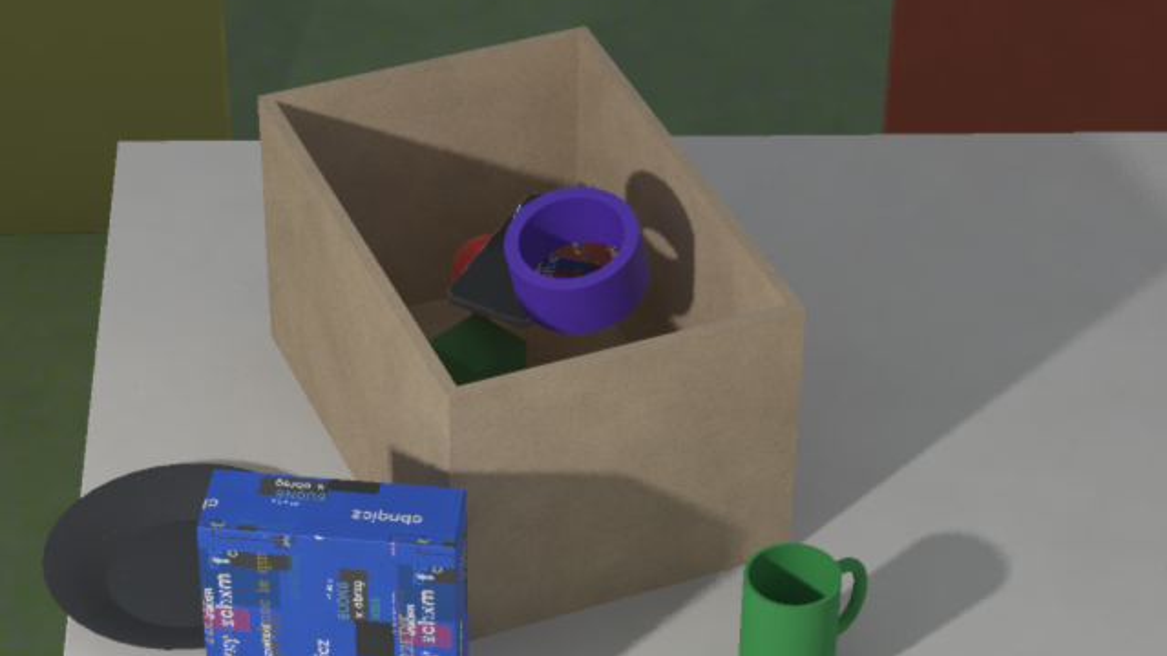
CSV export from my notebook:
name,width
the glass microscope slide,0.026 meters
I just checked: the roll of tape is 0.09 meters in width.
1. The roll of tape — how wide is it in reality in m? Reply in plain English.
Based on your figure, 0.09 meters.
